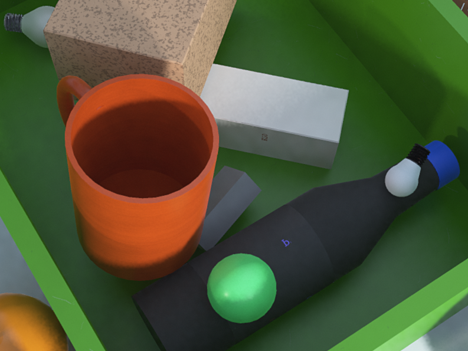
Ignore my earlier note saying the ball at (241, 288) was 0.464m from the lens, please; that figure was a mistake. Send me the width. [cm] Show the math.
Depth ≈ 43.2 cm
Edges: (207, 288), (275, 288)
Span in pixels = 275 − 207 = 68 px
Focal length ≈ 770 px
Physical span = depth × span in pixels / focal length = 43.2 × 68 / 770 = 3.8 cm
